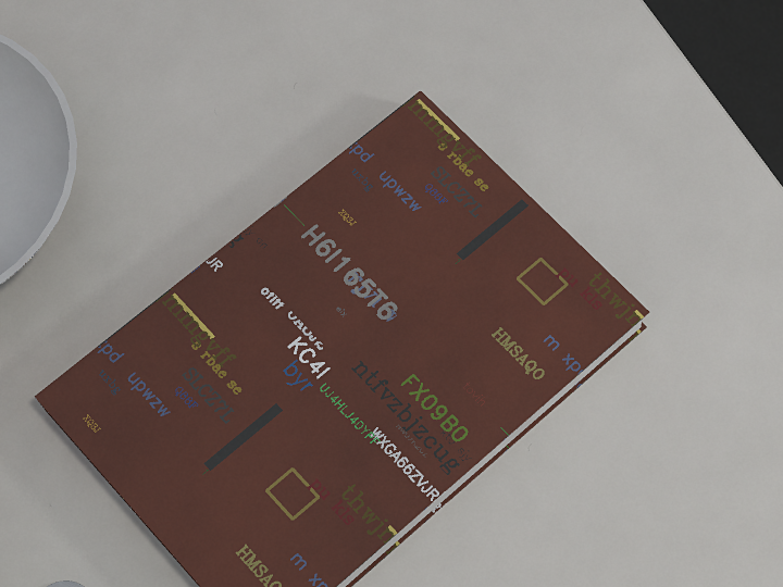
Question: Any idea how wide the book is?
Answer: Approximately 137 mm.

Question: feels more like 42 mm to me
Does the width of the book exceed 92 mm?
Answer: Yes

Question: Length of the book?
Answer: 199 mm or so.

